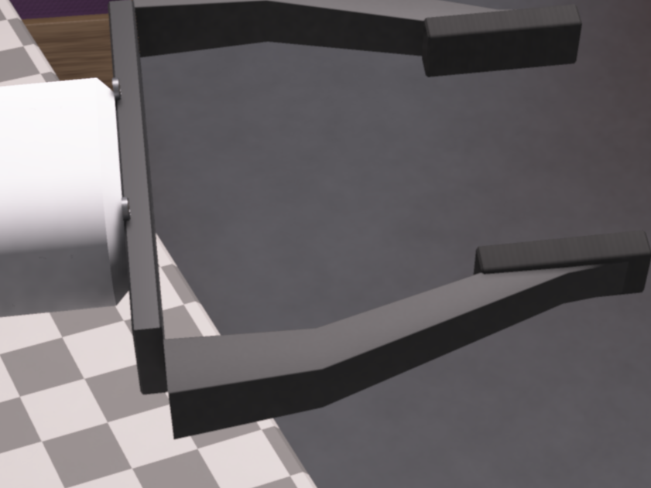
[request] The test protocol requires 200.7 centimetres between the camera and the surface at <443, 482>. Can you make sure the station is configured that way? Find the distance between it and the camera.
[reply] About 178.3 centimetres
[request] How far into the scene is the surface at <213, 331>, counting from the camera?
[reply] About 60 centimetres
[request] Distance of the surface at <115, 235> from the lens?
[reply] About 37.5 centimetres
